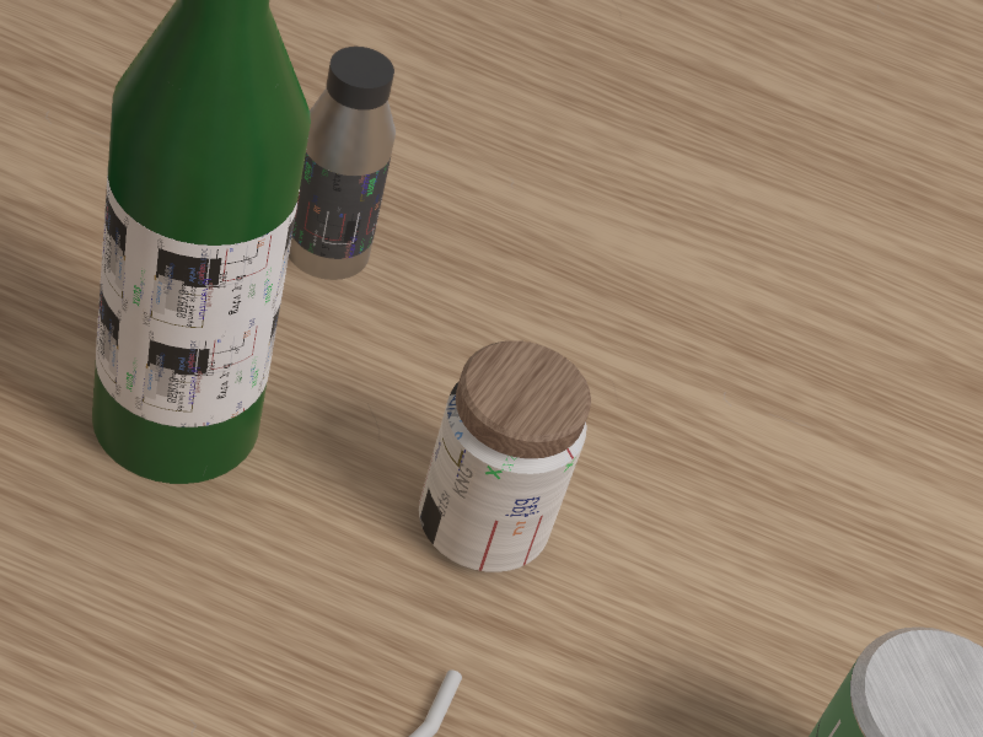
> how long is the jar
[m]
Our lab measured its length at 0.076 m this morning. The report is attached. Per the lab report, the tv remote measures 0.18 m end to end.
0.076 m end to end.
